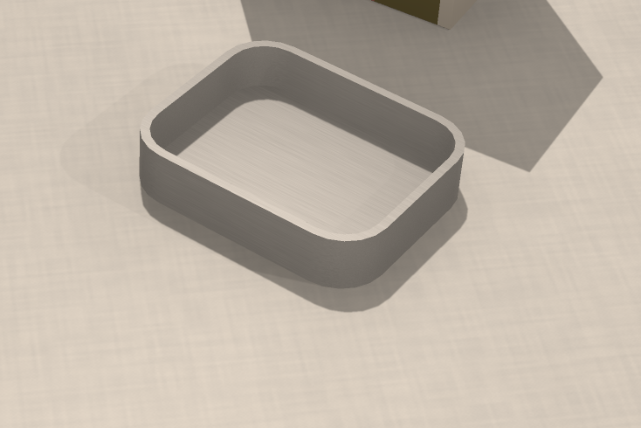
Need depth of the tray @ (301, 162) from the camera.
Its depth is about 0.697 m.
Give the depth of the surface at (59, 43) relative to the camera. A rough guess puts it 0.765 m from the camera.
Estimated at 0.743 m.
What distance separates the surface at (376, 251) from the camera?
Maybe 0.652 m.
